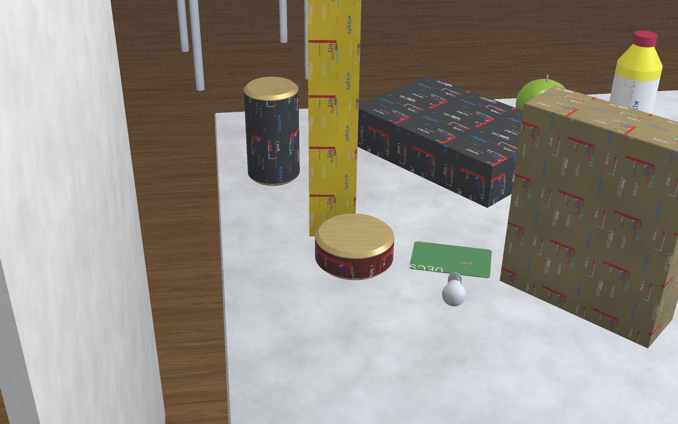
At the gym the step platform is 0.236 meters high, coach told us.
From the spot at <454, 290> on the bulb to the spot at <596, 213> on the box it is 0.156 meters.
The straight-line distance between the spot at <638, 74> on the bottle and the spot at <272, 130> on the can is 0.511 meters.
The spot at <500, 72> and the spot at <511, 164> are 2.067 meters apart.
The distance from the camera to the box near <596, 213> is 0.768 meters.
